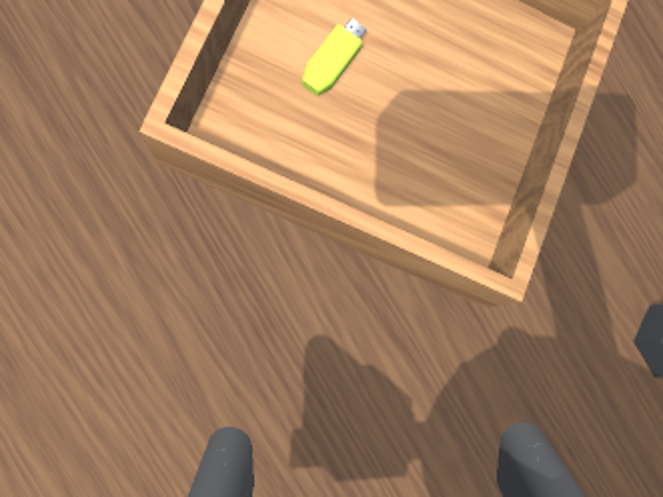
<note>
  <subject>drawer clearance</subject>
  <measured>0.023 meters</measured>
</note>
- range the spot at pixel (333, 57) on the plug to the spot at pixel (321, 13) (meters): 0.025
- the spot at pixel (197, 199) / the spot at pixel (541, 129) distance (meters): 0.15
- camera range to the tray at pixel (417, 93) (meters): 0.235
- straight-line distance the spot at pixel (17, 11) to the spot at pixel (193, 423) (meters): 0.175
